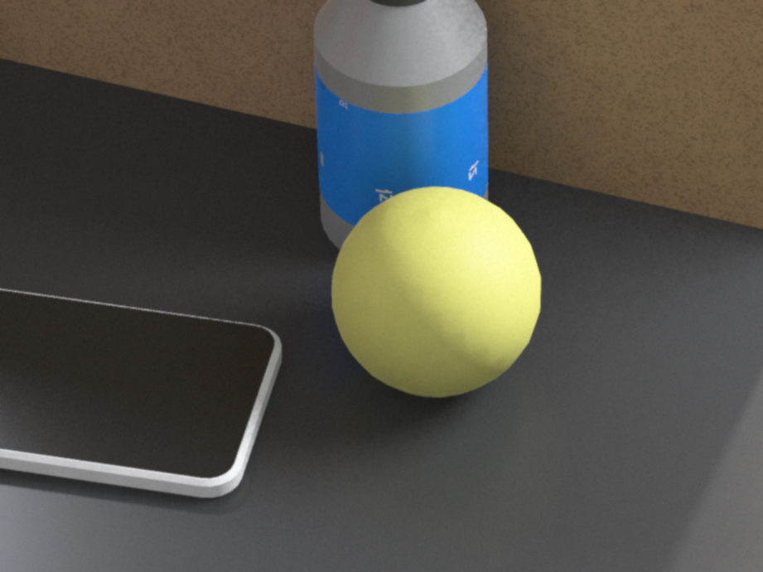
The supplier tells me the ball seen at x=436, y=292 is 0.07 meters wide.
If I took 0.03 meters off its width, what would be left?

It works out to 0.04 meters.

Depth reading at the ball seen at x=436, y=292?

The depth is 1.54 meters.

